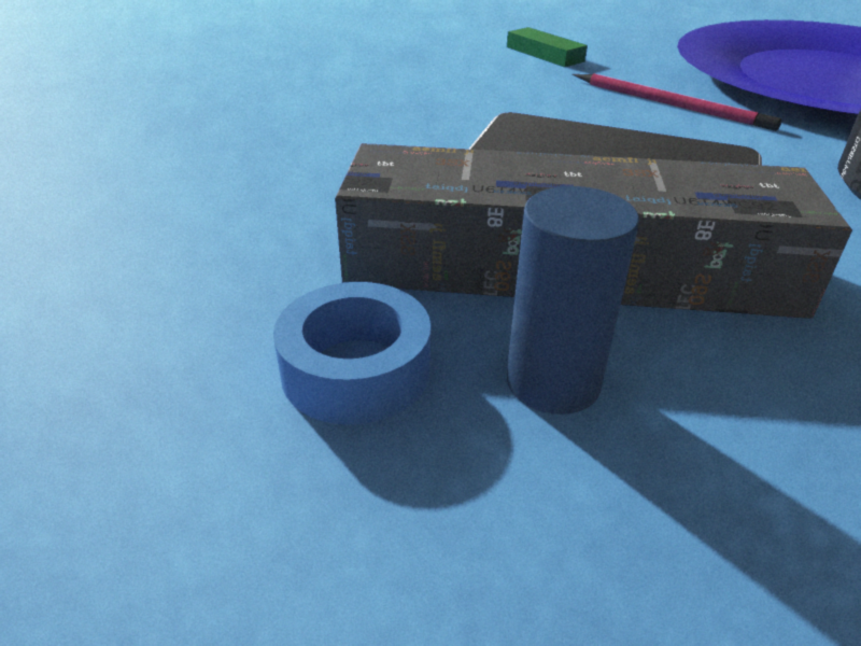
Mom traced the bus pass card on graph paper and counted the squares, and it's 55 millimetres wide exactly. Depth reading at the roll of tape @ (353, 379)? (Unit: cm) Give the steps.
Actual size ≈ 4.7 cm
Edge pixels: (277, 353), (429, 353)
Apparent size = 429 - 277 = 152 px
Focal length ≈ 670 px
Depth = focal length * actual size / apparent size = 670 * 4.7 / 152 = 20.7 cm
